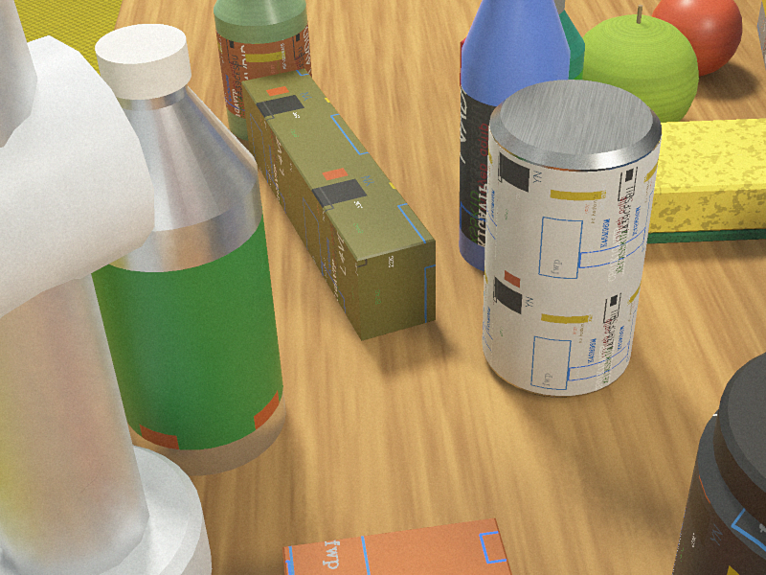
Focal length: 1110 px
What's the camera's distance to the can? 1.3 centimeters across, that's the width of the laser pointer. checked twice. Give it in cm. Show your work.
True span ≈ 6.4 cm
Edges: (485, 236), (647, 241)
Span in pixels = sqrt((647 - 485)^2 + (241 - 236)^2) = 162 px
Distance from the camera = focal length * true span / span in pixels = 1110 * 6.4 / 162 = 43.9 cm
